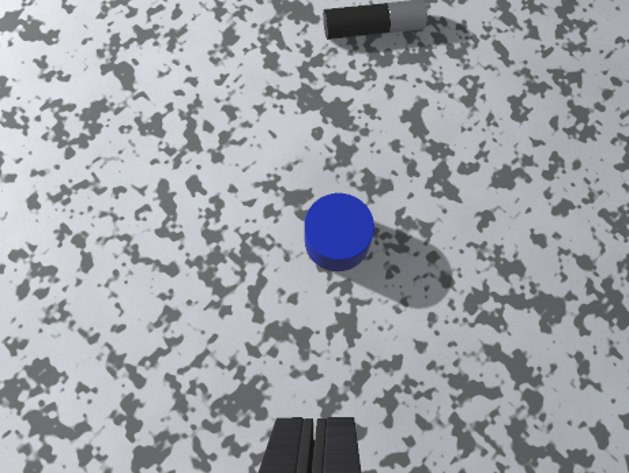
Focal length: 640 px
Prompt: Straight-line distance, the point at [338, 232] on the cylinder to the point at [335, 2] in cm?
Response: 13.2

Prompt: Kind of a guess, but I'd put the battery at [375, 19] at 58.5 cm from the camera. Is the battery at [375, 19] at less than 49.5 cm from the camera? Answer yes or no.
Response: yes

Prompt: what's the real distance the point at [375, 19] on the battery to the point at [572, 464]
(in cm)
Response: 22

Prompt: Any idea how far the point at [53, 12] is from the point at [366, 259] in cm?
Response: 19.7

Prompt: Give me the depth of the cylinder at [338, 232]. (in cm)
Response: 27.1

